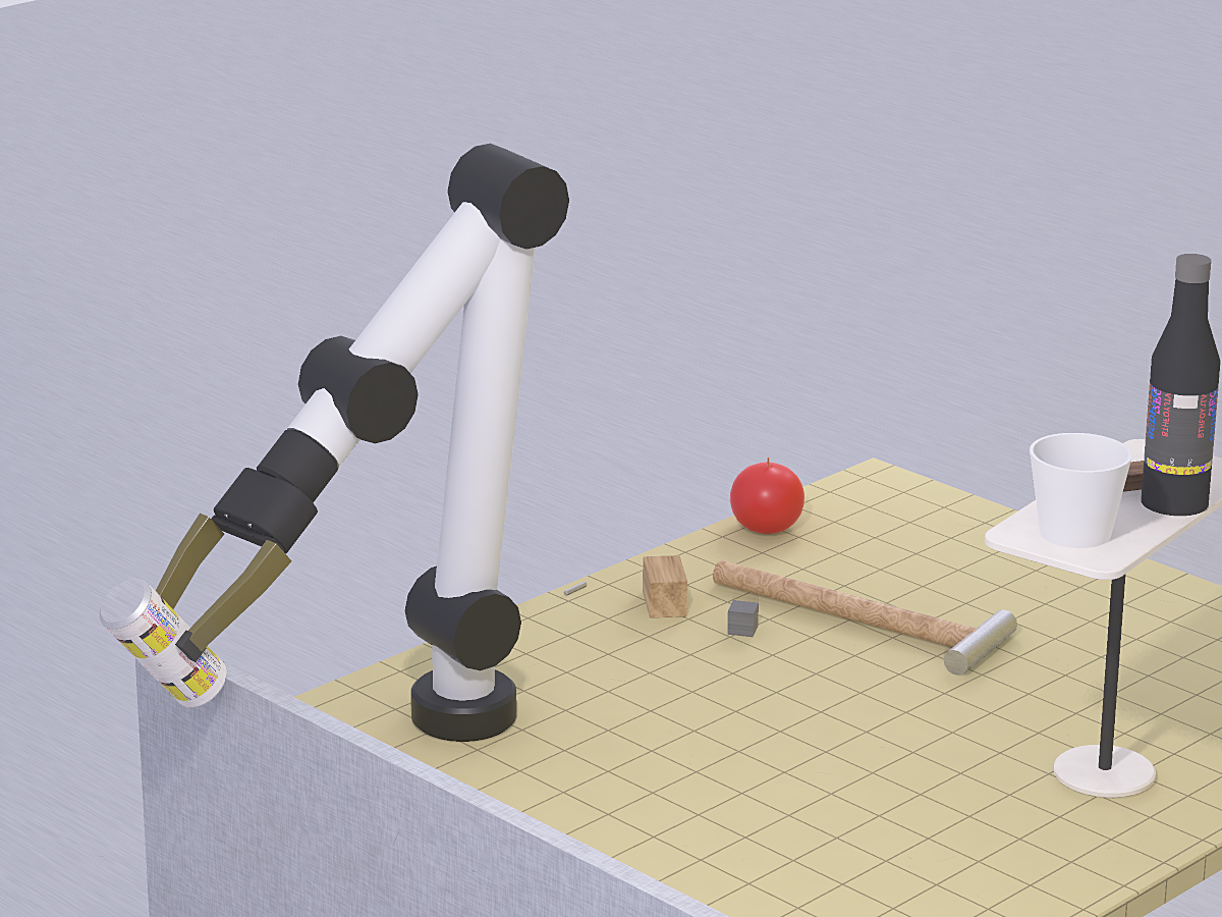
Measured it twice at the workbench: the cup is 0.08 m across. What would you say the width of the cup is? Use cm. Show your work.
Real span ≈ 8.0 cm, as given
So the width is 8.0 cm.
